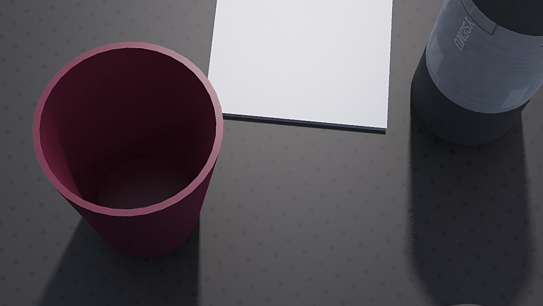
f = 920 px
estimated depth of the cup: 47 cm
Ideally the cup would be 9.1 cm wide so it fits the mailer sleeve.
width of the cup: 8.8 cm
